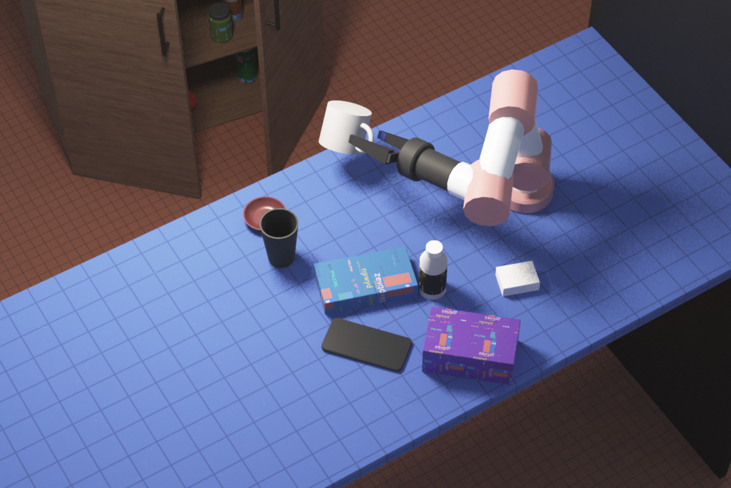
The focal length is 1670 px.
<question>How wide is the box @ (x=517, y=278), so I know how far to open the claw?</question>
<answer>0.07 meters</answer>
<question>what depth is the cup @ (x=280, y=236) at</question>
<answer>3.13 meters</answer>
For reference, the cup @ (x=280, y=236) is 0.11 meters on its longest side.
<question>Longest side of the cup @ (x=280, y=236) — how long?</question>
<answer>0.11 meters</answer>
